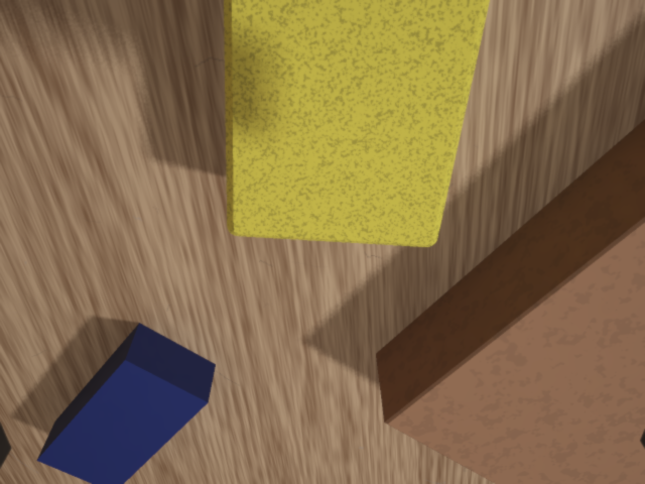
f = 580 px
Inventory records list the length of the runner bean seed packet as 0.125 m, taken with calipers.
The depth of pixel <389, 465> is 0.262 m.
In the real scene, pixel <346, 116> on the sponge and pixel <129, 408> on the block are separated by 0.14 m, point to point.
